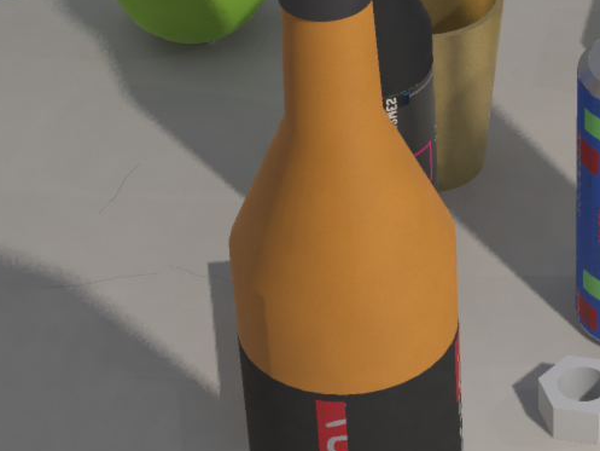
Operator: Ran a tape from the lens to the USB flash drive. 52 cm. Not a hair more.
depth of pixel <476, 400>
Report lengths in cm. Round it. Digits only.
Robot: 109
